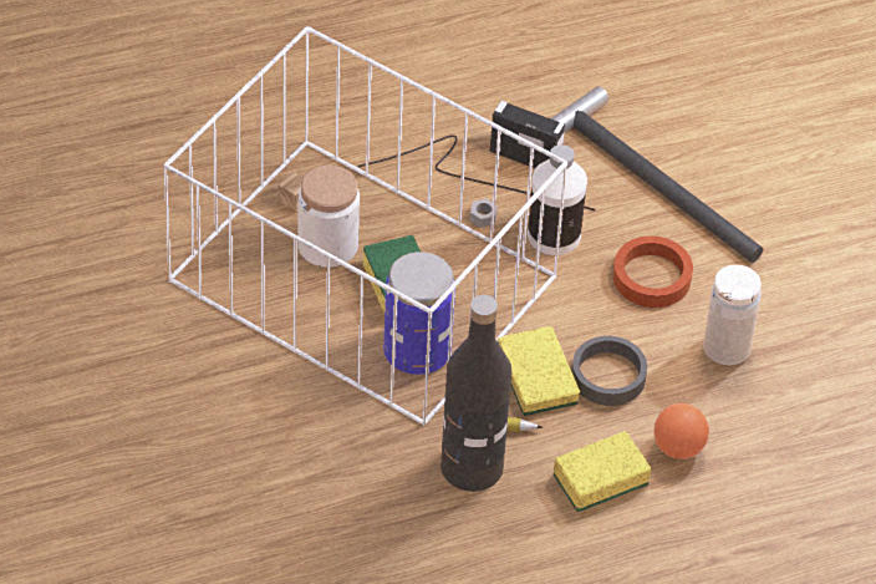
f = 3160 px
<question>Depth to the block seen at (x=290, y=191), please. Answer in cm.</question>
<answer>404</answer>
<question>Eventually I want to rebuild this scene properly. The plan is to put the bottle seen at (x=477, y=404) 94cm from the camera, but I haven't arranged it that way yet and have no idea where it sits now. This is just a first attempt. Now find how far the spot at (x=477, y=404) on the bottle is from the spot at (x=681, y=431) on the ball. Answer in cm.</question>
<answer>28</answer>
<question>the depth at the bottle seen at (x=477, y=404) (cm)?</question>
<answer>365</answer>
